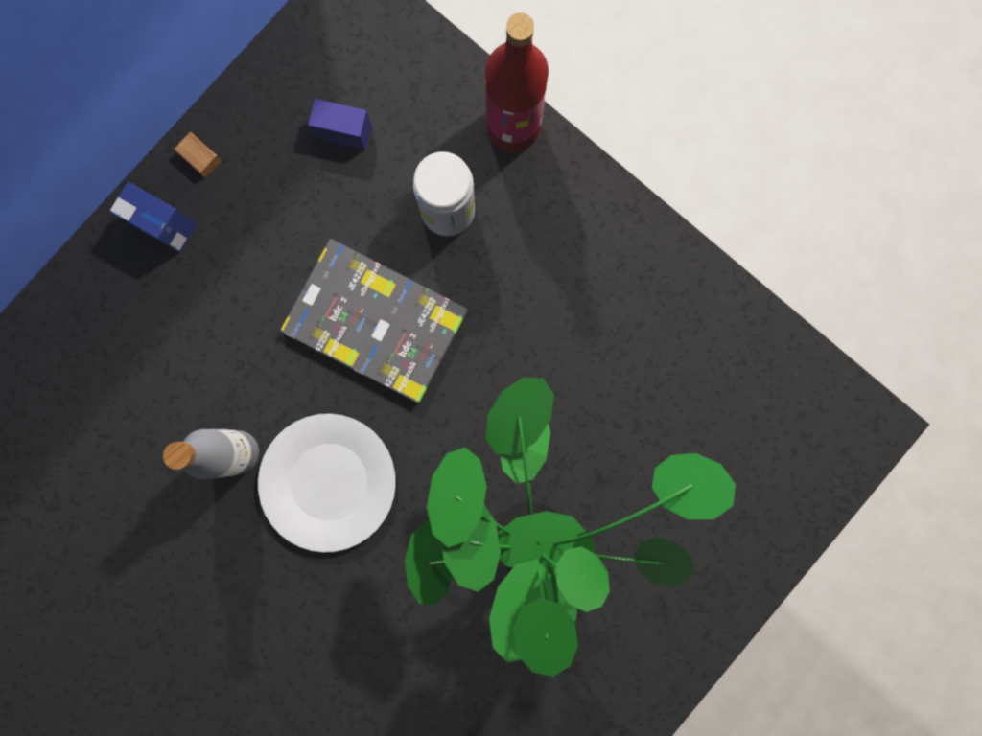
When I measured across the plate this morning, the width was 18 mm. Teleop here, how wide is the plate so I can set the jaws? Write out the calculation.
18 mm can't be right, so I'll go by the picture.
Depth ~ 118.8 cm
Opposite edges: (266, 452), (387, 513)
Size in the image = sqrt((387 - 266)**2 + (513 - 452)**2) = 136 px
Focal length ~ 890 px
Real size = depth * size in the image / focal length = 118.8 * 136 / 890 = 18.2 cm
